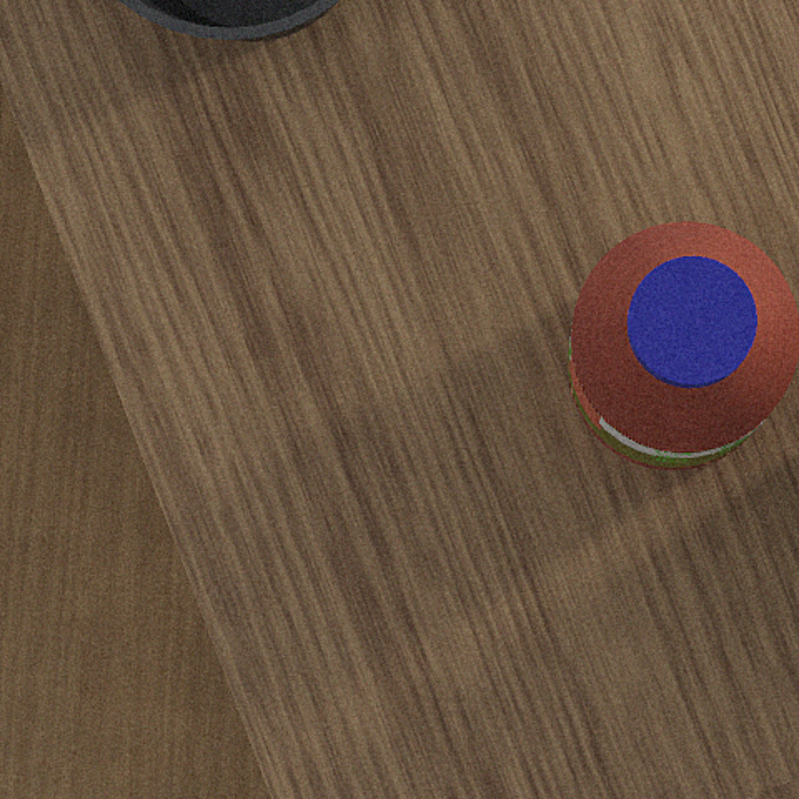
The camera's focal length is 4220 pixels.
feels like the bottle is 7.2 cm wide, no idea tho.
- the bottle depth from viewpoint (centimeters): 97.9
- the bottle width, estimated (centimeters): 5.5
